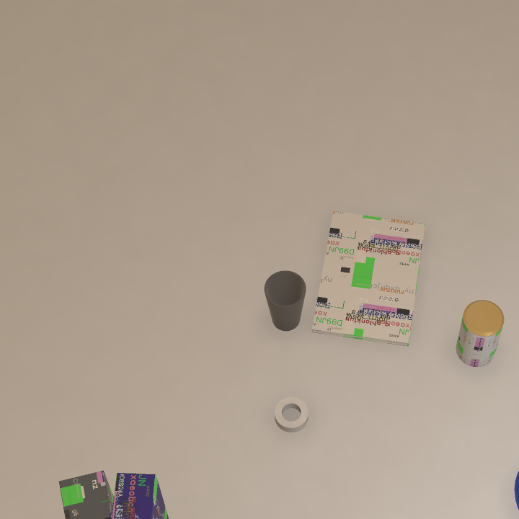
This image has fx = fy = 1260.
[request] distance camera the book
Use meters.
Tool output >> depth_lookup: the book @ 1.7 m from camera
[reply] 1.7 m
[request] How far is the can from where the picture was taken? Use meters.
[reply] ~1.6 m
